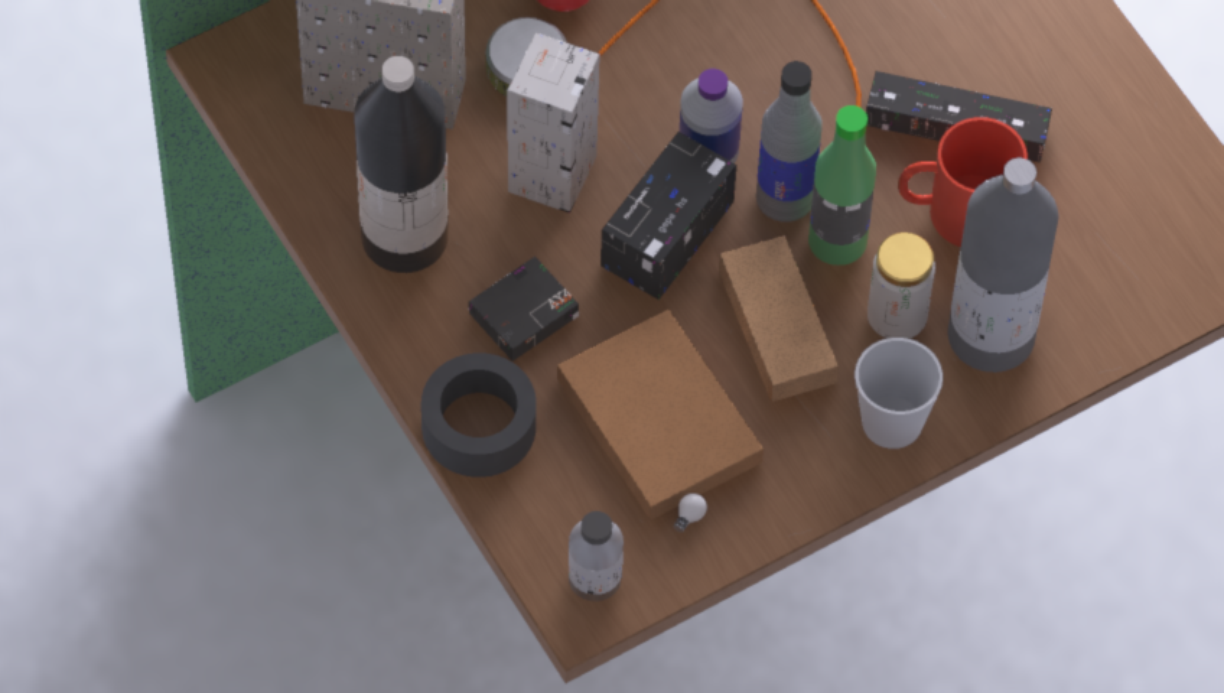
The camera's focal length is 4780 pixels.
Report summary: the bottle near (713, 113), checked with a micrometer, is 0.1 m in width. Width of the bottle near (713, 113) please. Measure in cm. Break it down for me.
True size = 10.0 cm (your figure)
No estimate is needed, so the answer is 10.0 cm.
